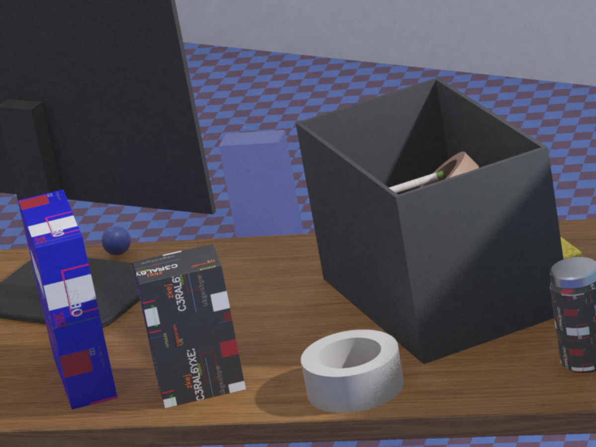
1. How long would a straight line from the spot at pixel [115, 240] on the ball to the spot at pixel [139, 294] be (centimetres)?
43 cm
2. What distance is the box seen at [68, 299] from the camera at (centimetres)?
327 cm
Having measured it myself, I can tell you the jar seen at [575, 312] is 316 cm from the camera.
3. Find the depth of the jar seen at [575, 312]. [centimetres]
316 cm
